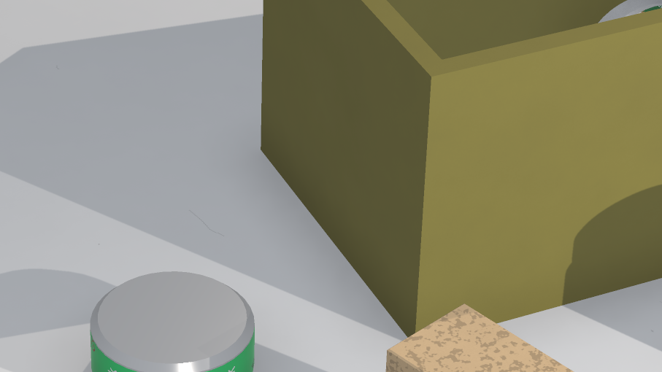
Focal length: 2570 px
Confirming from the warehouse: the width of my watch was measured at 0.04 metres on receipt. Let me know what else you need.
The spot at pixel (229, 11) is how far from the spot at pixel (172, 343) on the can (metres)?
0.38

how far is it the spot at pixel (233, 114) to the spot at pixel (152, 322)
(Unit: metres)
0.25

